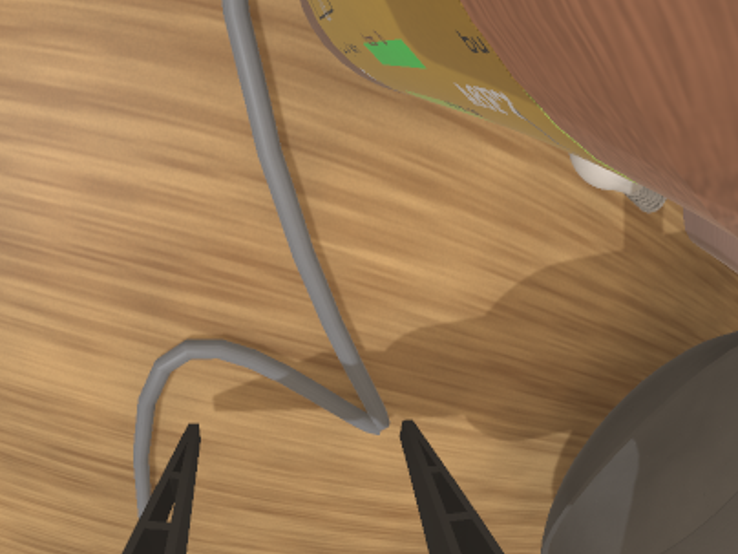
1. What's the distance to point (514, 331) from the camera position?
15.4 cm from the camera.
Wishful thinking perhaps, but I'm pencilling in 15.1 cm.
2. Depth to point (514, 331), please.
That's 15.4 cm.
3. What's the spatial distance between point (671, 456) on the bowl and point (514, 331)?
Close to 15.2 cm.
